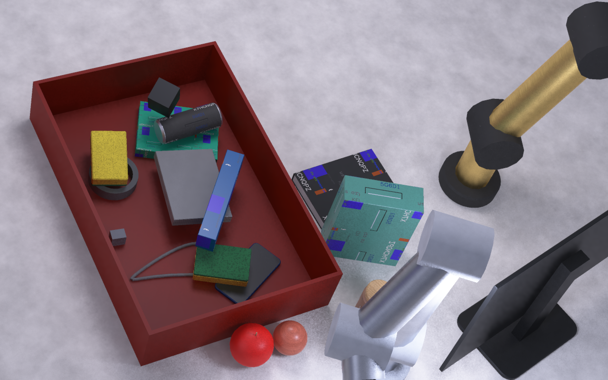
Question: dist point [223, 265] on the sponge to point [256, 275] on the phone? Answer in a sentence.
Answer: My estimate is 0.08 meters.

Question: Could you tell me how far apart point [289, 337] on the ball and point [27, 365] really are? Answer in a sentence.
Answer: I get 0.48 meters.

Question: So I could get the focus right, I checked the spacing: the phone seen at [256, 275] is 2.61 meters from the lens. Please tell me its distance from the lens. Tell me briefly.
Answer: 2.61 meters.

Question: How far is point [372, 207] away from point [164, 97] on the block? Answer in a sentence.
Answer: I get 0.47 meters.

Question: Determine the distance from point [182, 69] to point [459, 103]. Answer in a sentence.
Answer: It comes to 0.64 meters.

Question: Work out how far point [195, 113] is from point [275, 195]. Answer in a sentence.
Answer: I get 0.23 meters.

